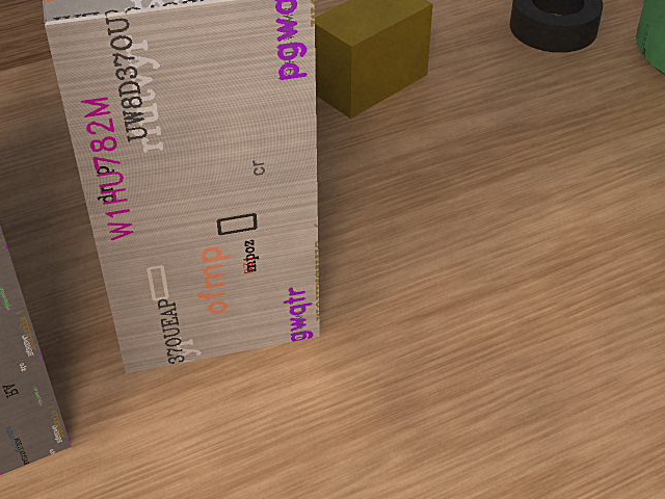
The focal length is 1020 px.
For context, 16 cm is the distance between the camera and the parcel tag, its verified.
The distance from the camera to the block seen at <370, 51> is 56 cm.
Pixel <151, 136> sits 36 cm from the camera.
